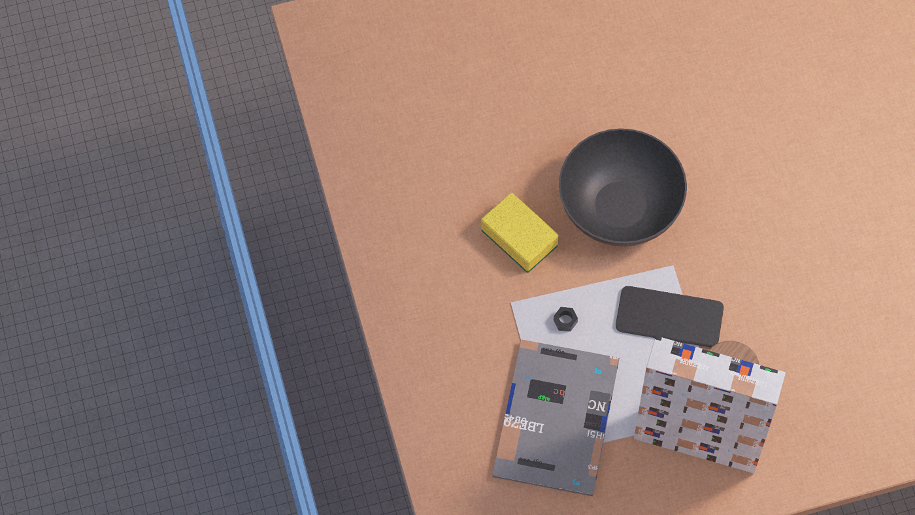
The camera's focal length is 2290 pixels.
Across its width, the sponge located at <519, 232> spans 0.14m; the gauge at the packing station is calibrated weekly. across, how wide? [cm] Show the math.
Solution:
Actual span ≈ 14.0 cm (from the question)
So the width is 14.0 cm.
